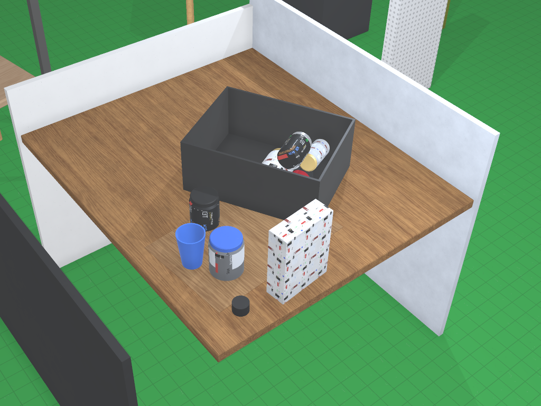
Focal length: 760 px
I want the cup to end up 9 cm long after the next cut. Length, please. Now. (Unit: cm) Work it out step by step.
Distance ~ 191.9 cm
Endpoints: (190, 223), (190, 269)
Span in pixels = 269 - 223 = 46 px
Physical span = distance * span in pixels / focal length = 191.9 * 46 / 760 = 11.6 cm
